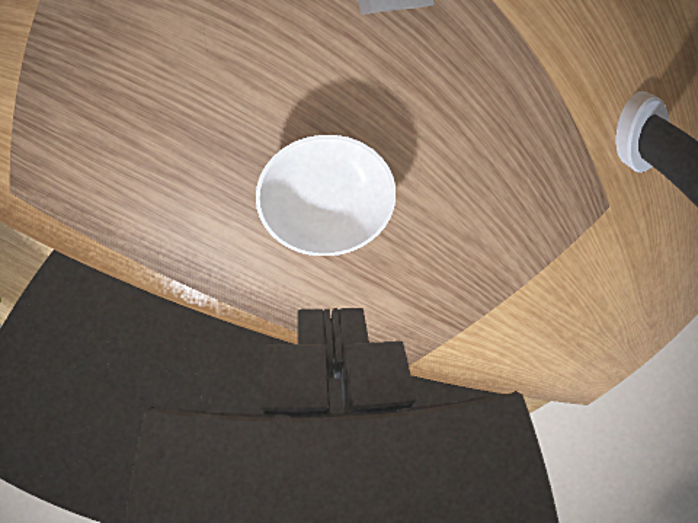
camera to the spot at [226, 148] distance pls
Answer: 21.2 cm
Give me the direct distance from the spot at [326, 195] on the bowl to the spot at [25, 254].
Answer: 193.3 cm
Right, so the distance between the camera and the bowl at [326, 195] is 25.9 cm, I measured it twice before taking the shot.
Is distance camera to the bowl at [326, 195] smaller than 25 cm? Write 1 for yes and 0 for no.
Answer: 0
